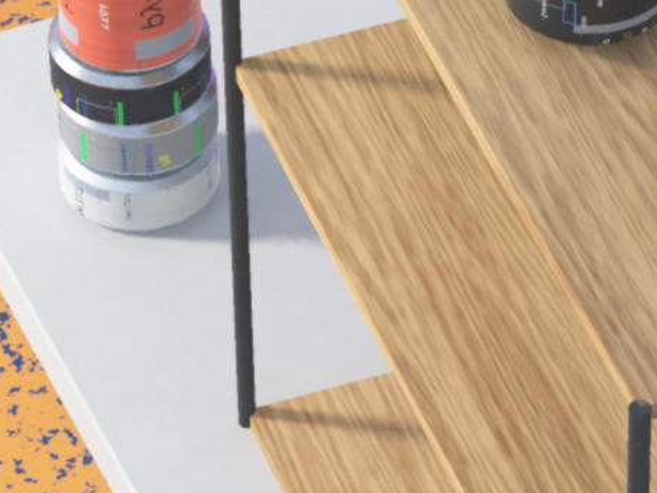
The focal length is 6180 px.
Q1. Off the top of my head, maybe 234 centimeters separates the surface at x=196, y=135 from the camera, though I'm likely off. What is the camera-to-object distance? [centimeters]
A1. 324

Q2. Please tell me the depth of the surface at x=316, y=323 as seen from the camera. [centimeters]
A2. 322

